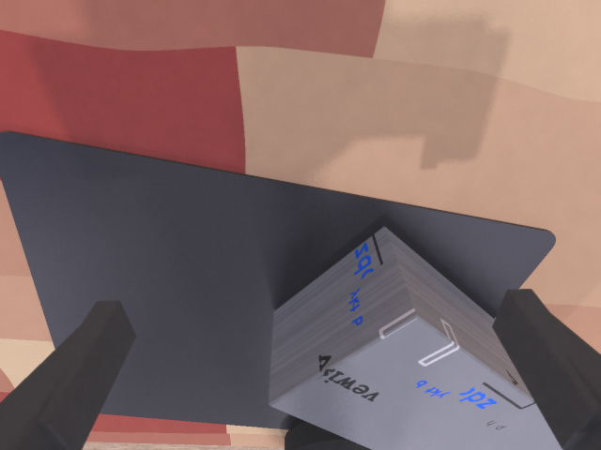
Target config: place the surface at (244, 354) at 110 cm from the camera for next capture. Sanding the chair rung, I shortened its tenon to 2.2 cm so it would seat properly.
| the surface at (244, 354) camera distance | 22.4 cm |
